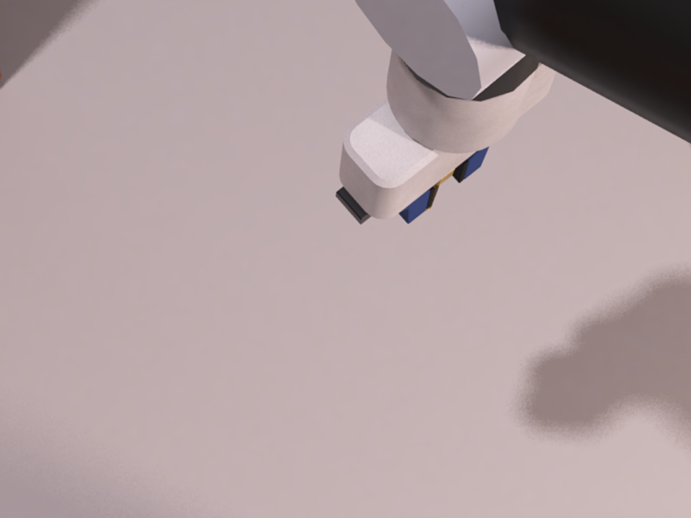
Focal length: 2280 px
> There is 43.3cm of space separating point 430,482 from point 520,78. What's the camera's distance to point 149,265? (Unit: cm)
115.1
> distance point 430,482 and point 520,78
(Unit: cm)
43.3
